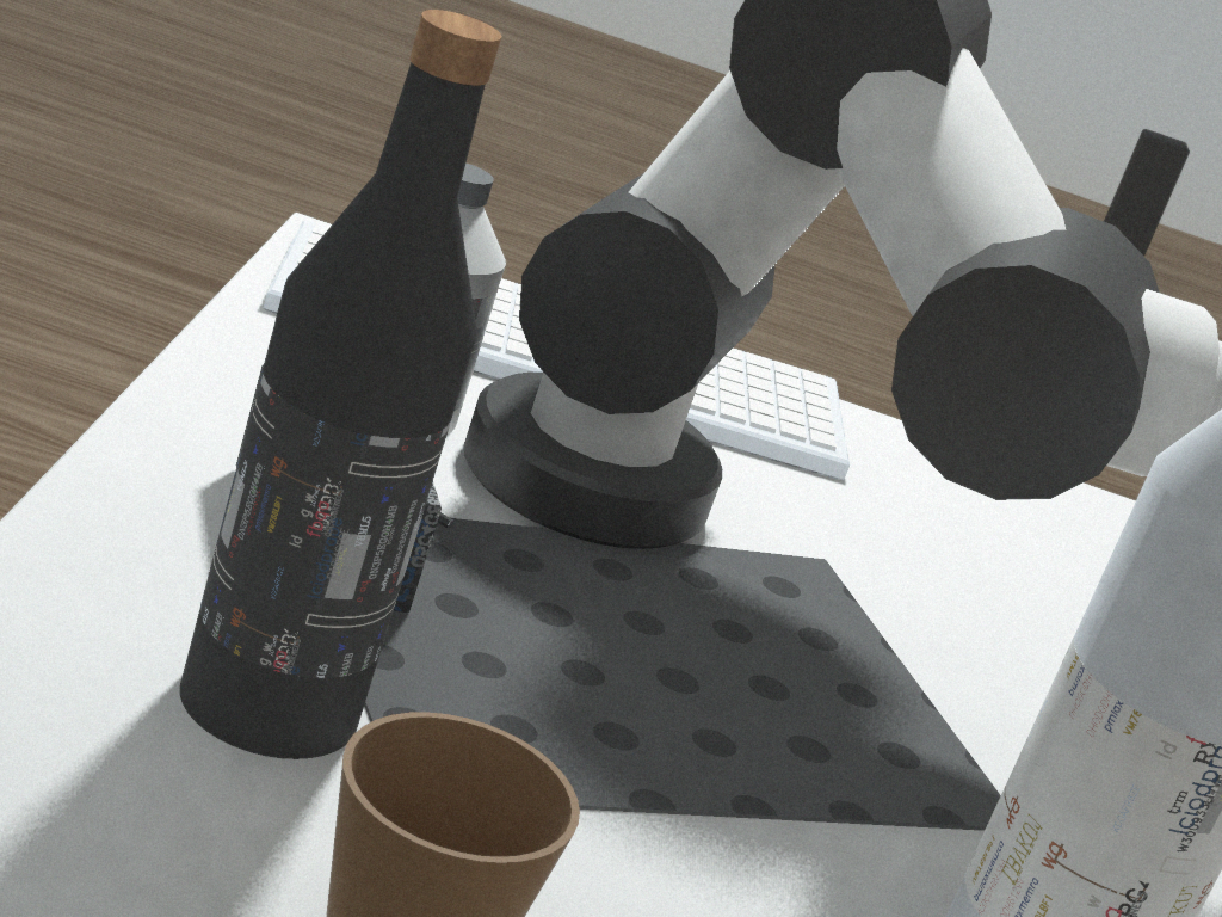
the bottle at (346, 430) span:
30.6 centimetres
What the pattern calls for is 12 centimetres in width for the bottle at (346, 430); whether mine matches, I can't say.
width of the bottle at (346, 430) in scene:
7.4 centimetres
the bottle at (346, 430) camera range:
82.4 centimetres
